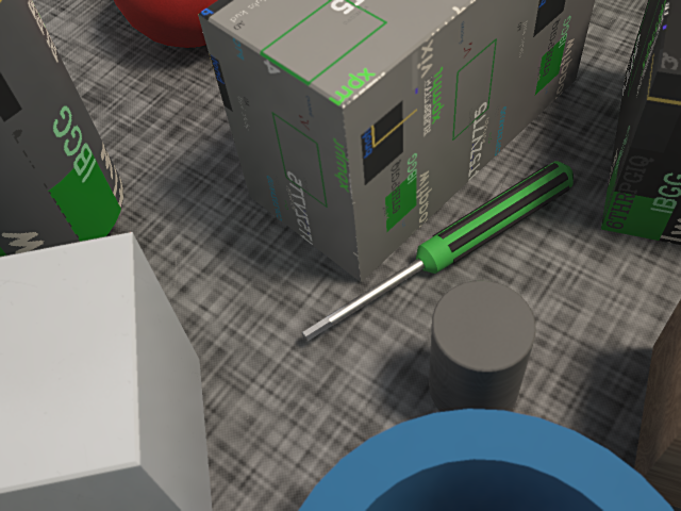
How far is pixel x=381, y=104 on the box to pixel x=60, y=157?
~4.3 inches
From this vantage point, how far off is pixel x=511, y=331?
~8.4 inches
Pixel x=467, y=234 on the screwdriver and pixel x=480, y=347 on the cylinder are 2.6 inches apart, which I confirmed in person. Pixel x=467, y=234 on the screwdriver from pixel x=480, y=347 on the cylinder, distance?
2.6 inches
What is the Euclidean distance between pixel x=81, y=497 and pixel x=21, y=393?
~1.1 inches
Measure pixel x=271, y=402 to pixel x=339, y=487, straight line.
~2.7 inches
